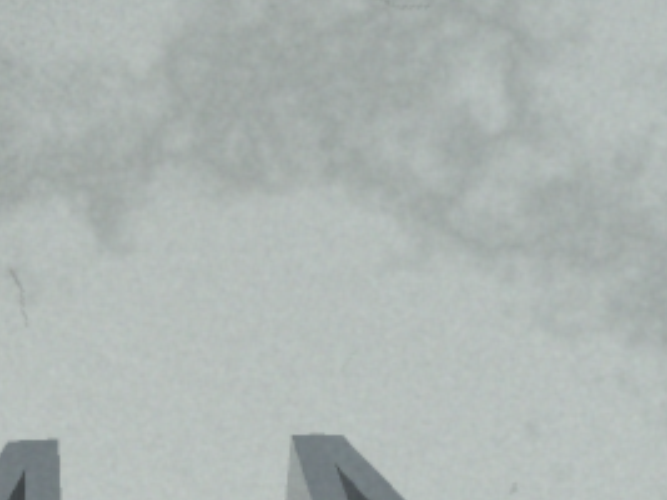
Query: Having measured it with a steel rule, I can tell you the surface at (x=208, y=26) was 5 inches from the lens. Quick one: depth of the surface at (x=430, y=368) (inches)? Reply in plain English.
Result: That's 5.5 inches.
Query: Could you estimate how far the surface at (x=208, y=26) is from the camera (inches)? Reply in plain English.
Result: 5 inches.
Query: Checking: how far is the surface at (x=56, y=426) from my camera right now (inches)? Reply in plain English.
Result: The camera is 5.2 inches from the surface at (x=56, y=426).
